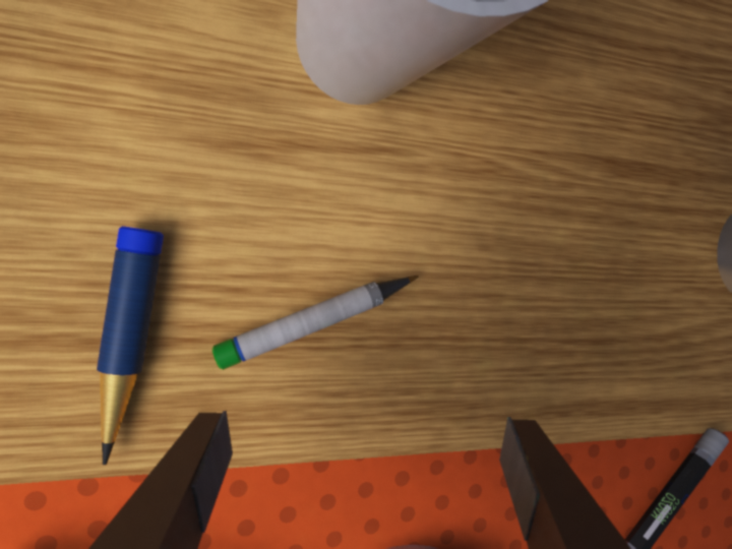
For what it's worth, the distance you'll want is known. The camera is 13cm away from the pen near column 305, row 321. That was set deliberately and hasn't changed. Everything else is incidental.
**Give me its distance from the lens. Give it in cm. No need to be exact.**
13cm

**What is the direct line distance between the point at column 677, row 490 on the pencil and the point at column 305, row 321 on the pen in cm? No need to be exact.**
16cm

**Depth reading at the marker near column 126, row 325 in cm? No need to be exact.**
11cm

